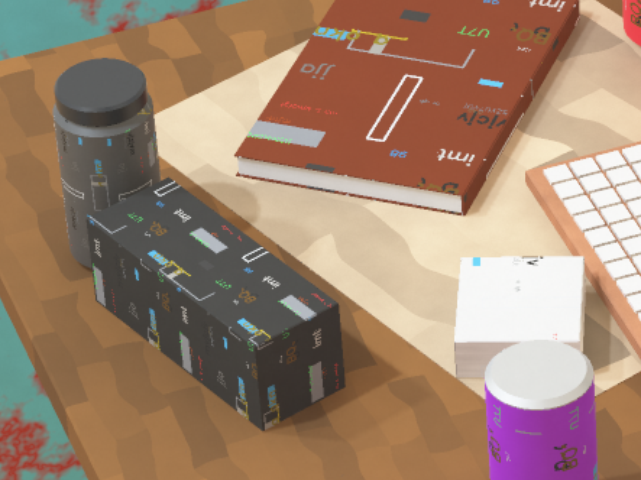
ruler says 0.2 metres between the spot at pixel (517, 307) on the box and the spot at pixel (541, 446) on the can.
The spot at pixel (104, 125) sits 2.9 metres from the camera.
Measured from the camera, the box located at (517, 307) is 2.8 metres away.
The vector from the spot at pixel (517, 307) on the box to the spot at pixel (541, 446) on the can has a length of 0.2 metres.
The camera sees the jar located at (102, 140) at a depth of 2.9 metres.
